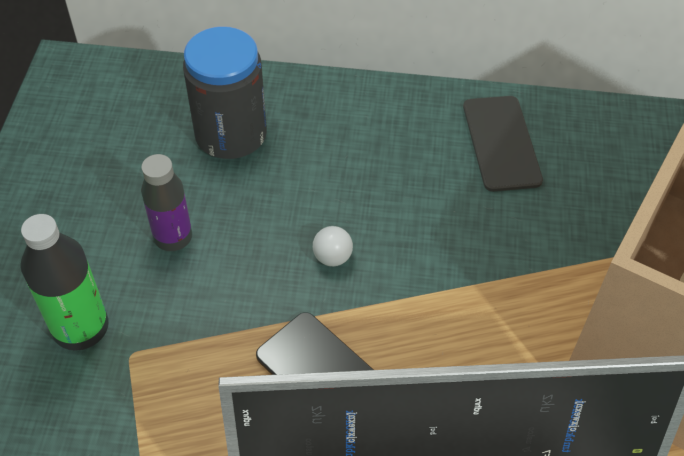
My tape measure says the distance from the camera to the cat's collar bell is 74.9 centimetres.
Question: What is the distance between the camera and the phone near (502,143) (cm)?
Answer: 111.8 centimetres.

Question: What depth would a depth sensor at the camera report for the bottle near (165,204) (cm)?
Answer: 96.6 centimetres.

